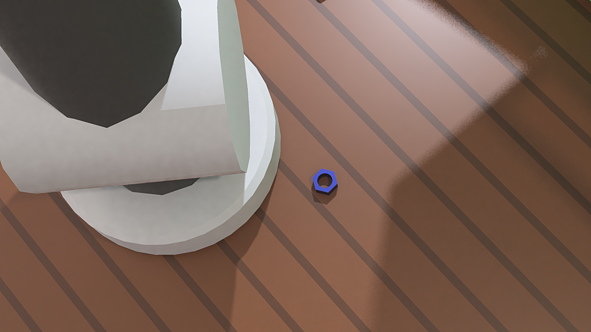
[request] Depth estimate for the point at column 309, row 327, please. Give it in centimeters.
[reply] ~54 cm
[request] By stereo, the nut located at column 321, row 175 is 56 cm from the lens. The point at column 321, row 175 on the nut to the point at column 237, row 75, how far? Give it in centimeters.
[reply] ~10 cm
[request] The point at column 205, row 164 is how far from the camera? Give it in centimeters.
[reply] ~46 cm
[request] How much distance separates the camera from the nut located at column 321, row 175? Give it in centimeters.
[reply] 56 cm
